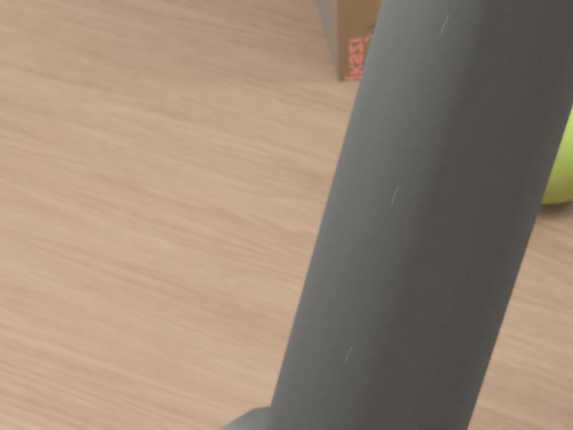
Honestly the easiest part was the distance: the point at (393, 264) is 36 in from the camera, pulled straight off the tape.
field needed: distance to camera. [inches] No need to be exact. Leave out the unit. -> 36
